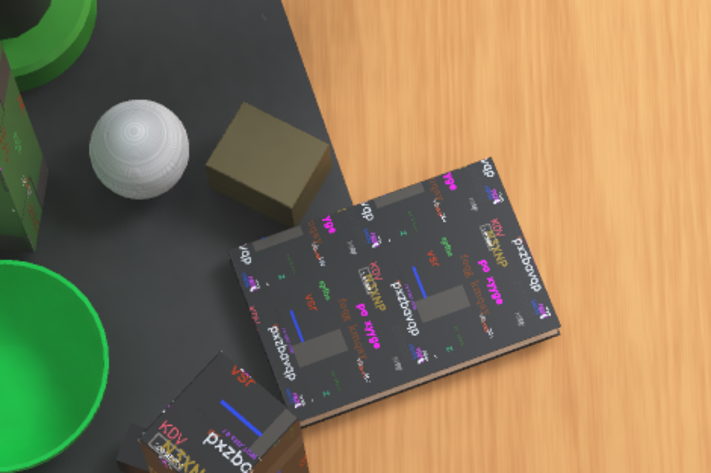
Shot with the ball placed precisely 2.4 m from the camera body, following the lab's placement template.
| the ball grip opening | 0.08 m |
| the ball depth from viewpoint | 2.4 m |
